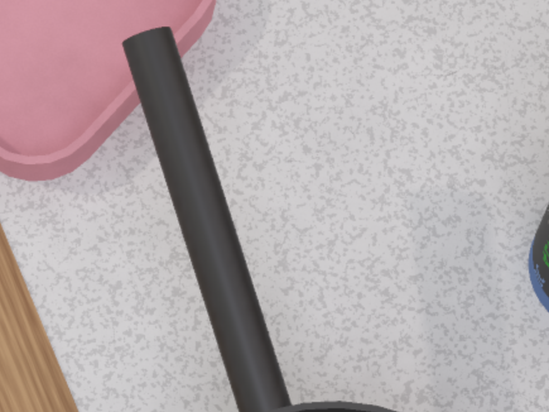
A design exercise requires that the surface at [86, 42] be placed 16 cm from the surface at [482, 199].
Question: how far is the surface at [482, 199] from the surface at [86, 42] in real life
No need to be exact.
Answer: About 20 cm

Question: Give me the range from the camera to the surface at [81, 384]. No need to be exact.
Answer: About 111 cm

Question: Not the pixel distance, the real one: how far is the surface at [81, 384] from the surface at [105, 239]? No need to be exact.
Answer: About 7 cm

